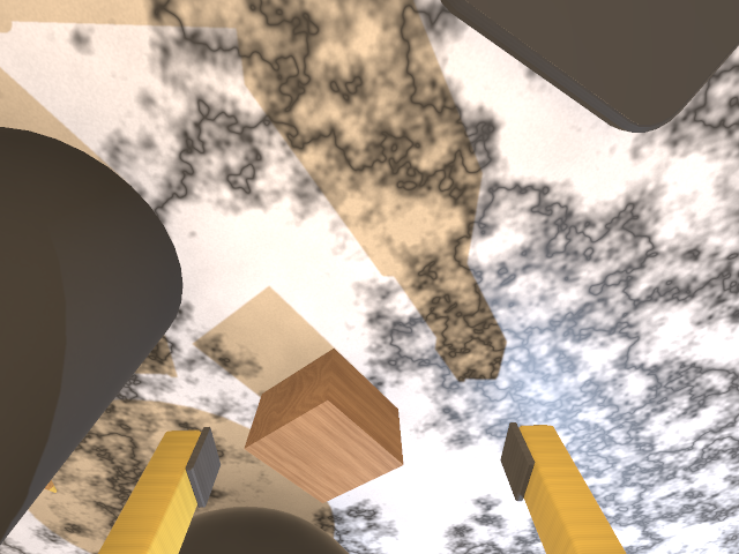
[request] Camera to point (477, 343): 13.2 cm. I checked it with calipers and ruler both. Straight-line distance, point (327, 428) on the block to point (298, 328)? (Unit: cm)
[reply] 3.4 cm
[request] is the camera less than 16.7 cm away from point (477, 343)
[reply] Yes
